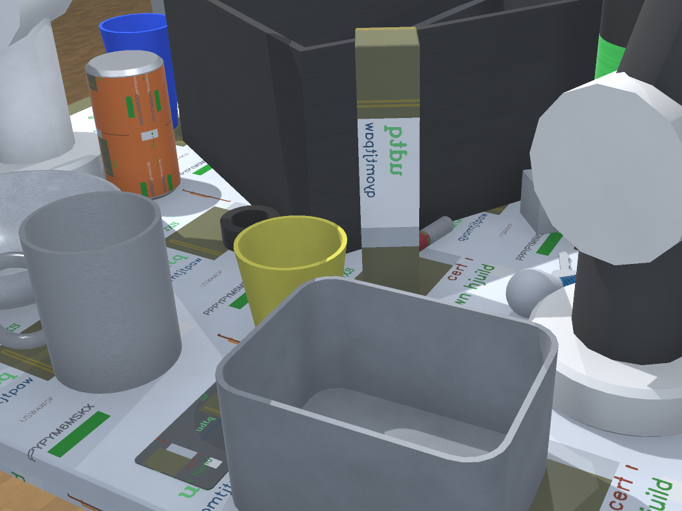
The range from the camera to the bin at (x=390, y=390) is 53.5cm.
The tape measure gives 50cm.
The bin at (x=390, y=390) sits 50cm from the camera.
